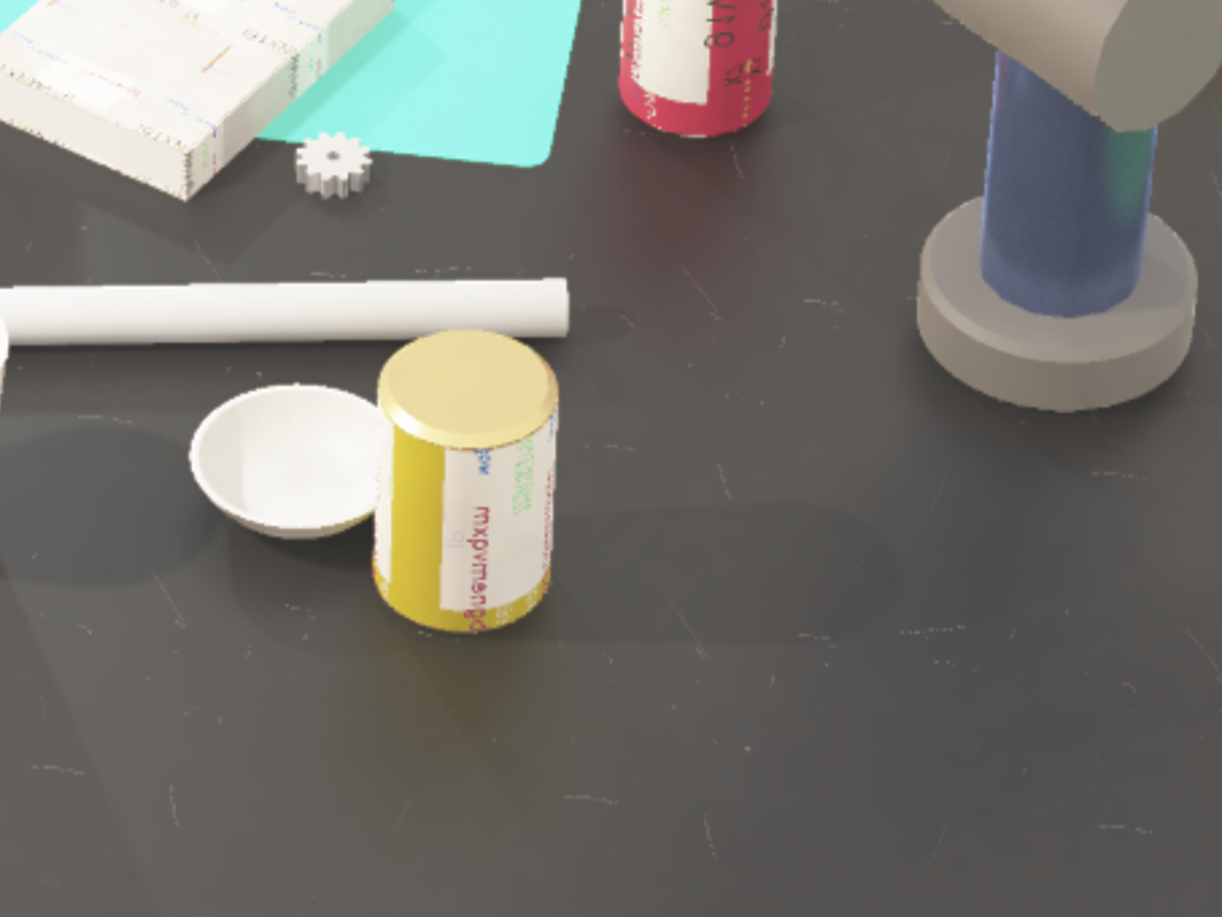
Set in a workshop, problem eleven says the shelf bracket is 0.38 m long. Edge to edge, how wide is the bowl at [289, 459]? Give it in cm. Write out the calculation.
Depth ≈ 312.9 cm
Endpoints: (192, 462), (376, 462)
Size in the image = 376 - 192 = 184 px
Focal length ≈ 7340 px
Actual size = depth * size in the image / focal length = 312.9 * 184 / 7340 = 7.8 cm
